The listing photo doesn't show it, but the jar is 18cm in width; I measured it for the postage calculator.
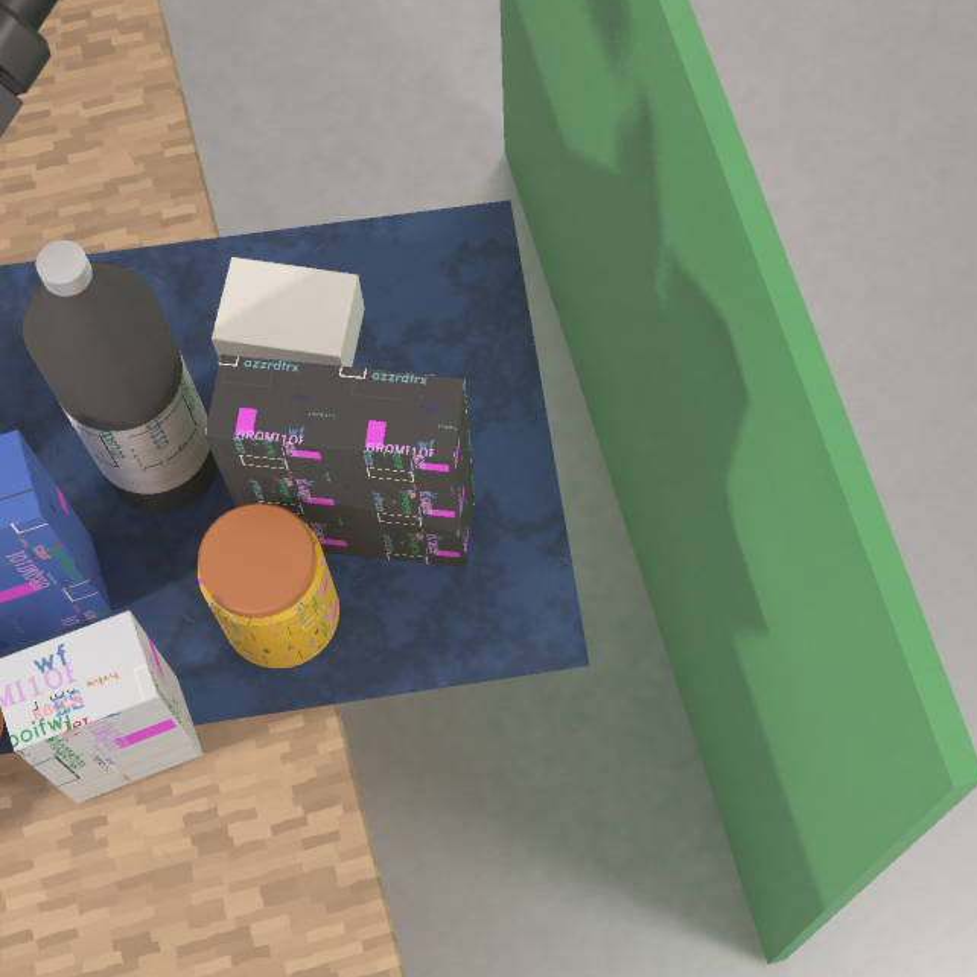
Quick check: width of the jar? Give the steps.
Actual size = 18.0 cm (as stated)
Answer: 18.0 cm
